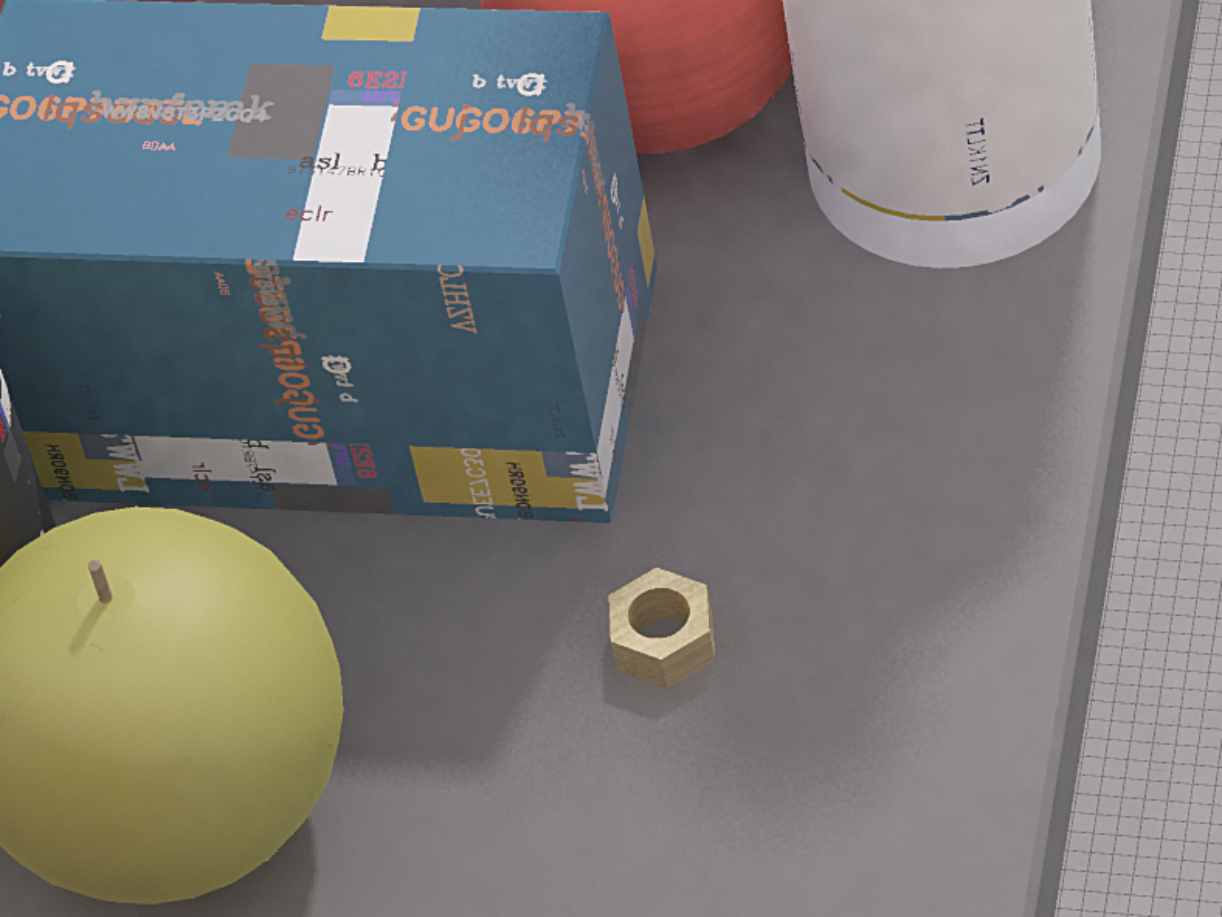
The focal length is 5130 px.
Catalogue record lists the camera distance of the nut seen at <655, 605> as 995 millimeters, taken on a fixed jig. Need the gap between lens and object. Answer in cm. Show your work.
Depth = 99.5 cm (given)
No estimate is needed, so the answer is 99.5 cm.
